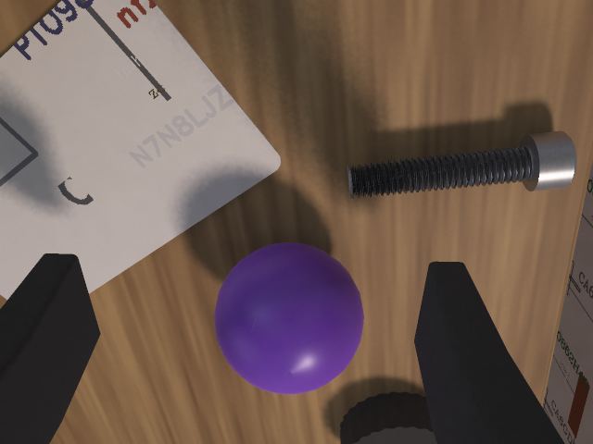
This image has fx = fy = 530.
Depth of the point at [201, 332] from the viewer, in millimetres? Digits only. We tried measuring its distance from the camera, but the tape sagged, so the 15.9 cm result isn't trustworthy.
152
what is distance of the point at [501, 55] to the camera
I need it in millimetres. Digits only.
110
